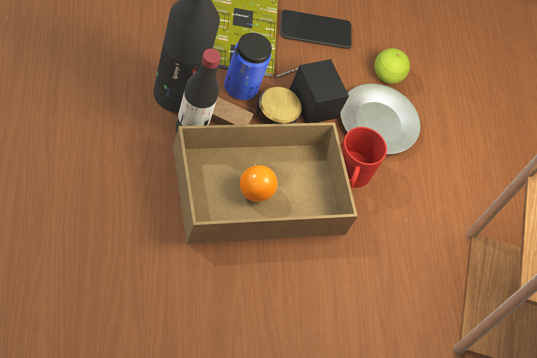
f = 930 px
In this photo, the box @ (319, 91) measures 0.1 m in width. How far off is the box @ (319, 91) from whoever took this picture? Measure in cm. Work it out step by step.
Physical size: about 10.0 cm (as stated)
Endpoints: (300, 100), (341, 81)
Size in the image = sqrt((341 - 300)^2 + (100 - 81)^2) = 45 px
Depth = focal length * physical size / size in the image = 930 * 10.0 / 45 = 206.7 cm
